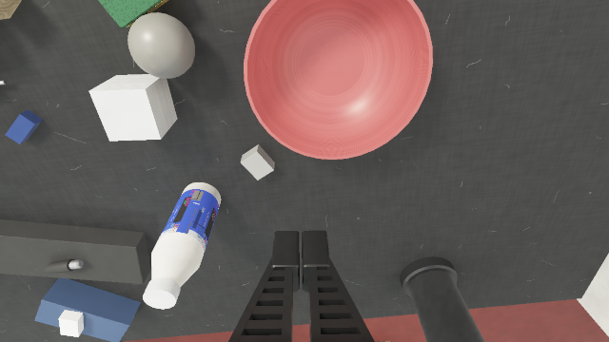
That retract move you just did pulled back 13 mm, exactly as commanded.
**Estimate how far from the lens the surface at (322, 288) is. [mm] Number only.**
102

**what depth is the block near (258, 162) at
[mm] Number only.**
370

